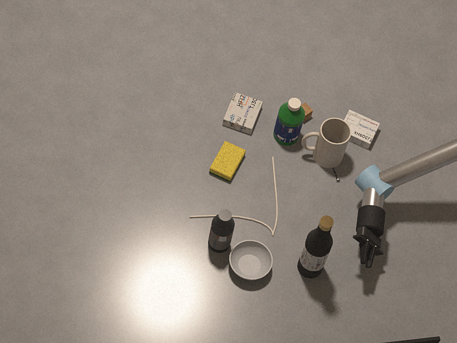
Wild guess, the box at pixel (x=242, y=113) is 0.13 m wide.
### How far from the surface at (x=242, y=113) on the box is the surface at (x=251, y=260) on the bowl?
0.39 m

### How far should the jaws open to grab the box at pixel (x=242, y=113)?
0.08 m

